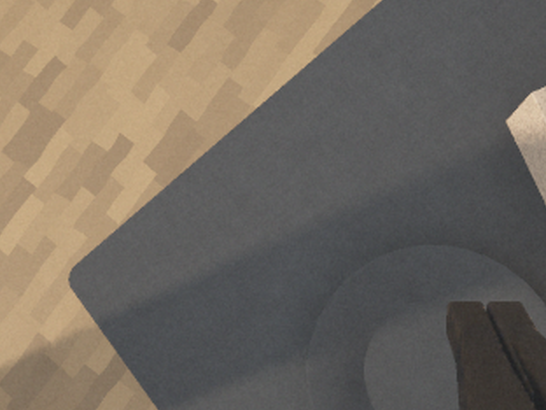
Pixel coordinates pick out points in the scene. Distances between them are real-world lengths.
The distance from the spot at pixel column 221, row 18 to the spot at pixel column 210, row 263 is 0.167 m.
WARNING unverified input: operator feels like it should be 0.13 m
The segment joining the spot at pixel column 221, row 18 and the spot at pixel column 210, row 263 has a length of 0.167 m.
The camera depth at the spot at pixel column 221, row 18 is 0.421 m.
